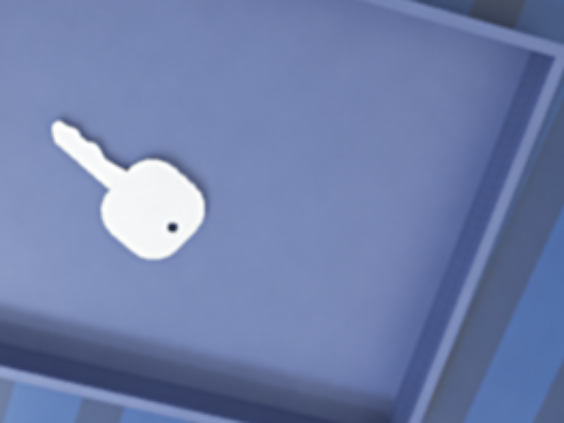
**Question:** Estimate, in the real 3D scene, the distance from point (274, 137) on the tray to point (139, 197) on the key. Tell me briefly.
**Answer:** Just about 0.041 meters.

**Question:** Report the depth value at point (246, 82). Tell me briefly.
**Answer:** 0.269 meters from the camera.

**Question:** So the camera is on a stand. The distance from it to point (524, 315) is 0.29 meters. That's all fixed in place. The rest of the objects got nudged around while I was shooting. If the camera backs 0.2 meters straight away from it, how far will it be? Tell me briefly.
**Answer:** That comes to 0.49 meters.

